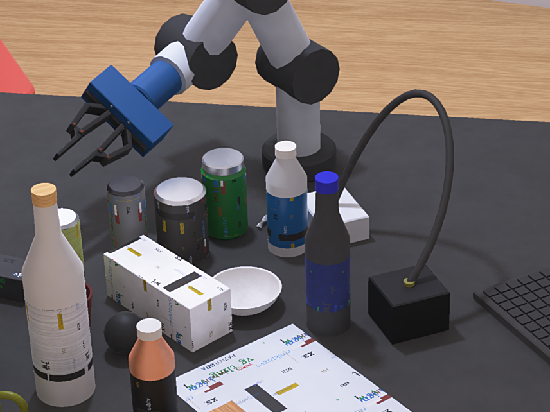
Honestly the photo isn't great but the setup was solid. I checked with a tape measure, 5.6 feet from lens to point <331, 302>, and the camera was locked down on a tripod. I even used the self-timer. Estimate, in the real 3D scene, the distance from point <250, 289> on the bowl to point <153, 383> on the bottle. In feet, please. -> 0.9
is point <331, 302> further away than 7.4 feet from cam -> no
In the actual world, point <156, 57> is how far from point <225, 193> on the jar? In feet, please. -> 0.6
